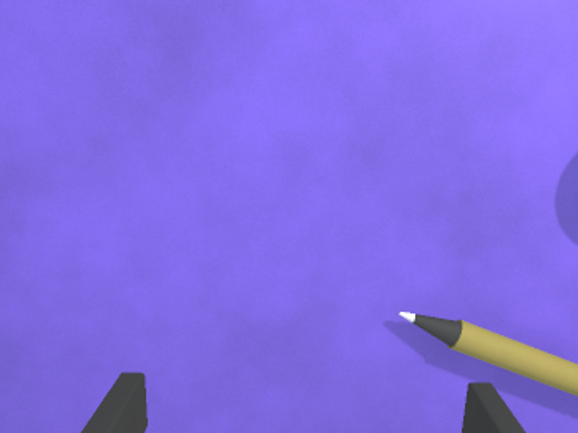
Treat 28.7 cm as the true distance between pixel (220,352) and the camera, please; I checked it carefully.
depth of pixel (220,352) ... 28.7 cm.
